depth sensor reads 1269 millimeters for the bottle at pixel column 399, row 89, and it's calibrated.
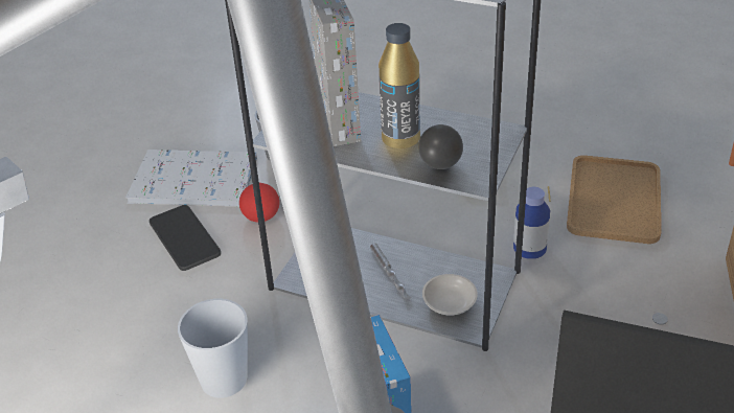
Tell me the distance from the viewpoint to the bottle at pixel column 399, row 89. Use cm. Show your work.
Depth = 126.9 cm (from the question)
There's nothing to calculate: the depth is 126.9 cm.
